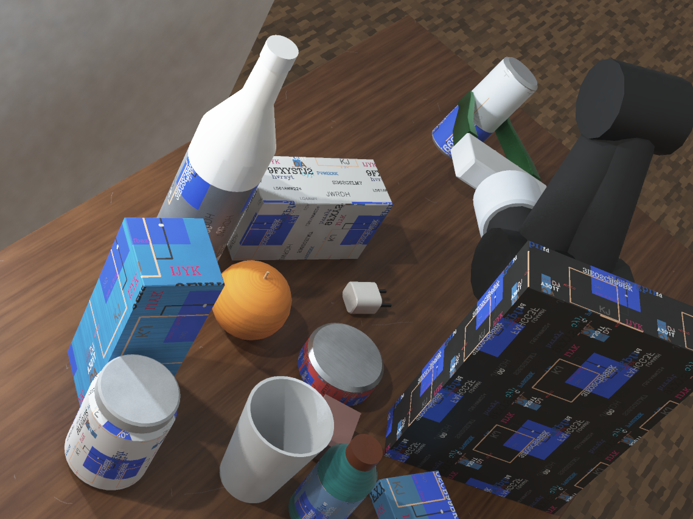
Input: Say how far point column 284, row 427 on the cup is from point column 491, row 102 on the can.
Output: Approx. 19.4 inches.
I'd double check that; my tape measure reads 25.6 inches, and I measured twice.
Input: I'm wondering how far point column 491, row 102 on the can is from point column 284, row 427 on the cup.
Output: 25.6 inches.
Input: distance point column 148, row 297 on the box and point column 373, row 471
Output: Approx. 13.4 inches.
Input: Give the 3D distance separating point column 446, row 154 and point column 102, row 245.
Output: Approx. 22.8 inches.
